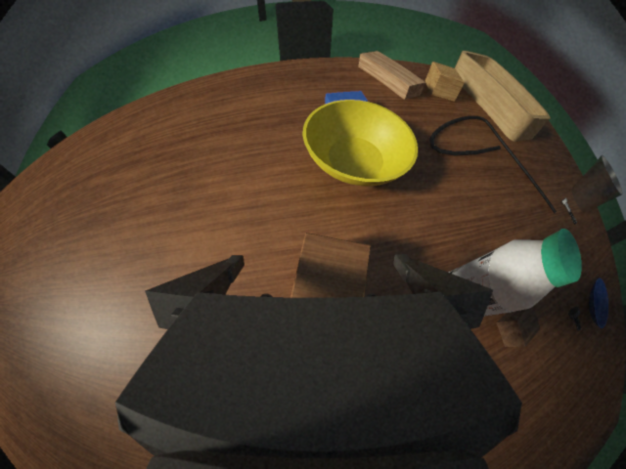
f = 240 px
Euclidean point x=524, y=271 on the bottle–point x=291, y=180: 21 cm.
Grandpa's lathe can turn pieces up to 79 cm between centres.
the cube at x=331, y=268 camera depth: 16 cm.
